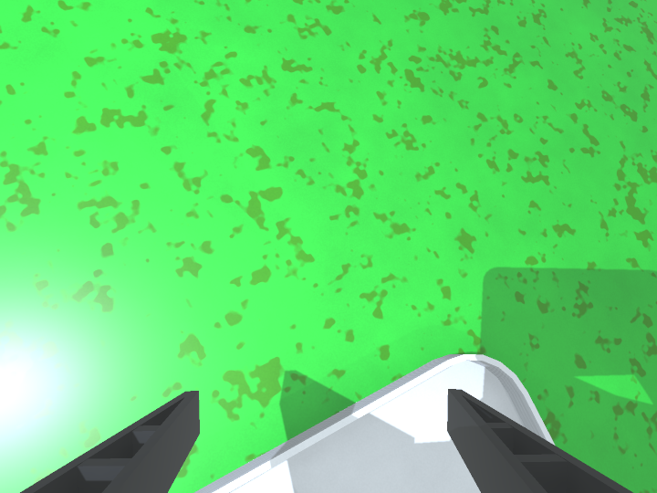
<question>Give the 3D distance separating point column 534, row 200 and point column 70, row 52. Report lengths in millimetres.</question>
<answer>approximately 253 mm</answer>
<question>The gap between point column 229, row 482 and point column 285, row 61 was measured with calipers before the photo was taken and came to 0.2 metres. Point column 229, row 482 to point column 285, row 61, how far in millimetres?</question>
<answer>200 mm</answer>
